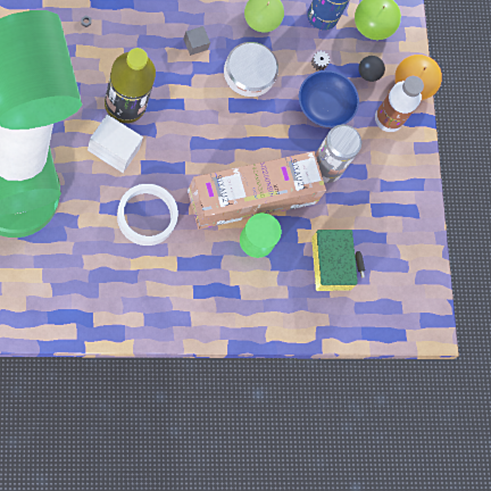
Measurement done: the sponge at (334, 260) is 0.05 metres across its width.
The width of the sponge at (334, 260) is 0.05 metres.
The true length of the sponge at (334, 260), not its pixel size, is 0.07 metres.
